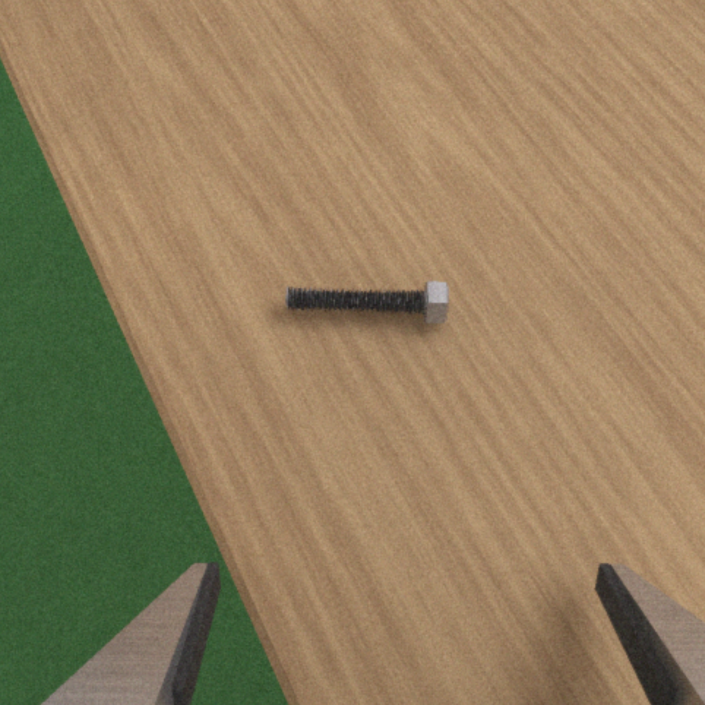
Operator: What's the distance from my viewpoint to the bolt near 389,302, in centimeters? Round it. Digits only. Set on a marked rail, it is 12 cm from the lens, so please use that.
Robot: 12
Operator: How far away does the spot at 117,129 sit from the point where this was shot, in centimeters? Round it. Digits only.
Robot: 14
